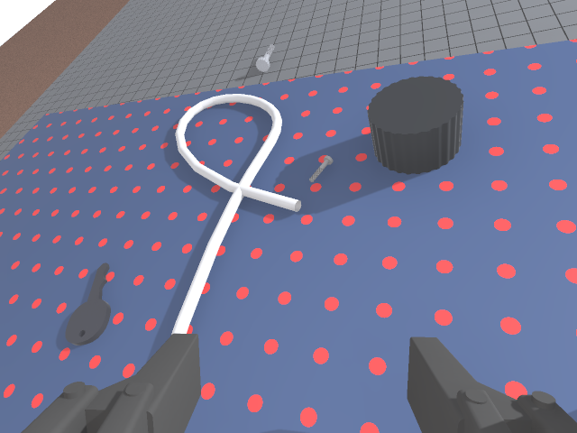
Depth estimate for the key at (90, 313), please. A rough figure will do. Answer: roughly 20 cm
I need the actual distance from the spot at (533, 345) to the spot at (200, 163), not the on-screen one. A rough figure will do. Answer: roughly 21 cm
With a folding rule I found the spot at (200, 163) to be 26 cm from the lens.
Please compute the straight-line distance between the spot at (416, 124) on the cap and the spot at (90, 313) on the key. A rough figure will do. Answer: roughly 21 cm
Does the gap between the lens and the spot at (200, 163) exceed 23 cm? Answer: yes
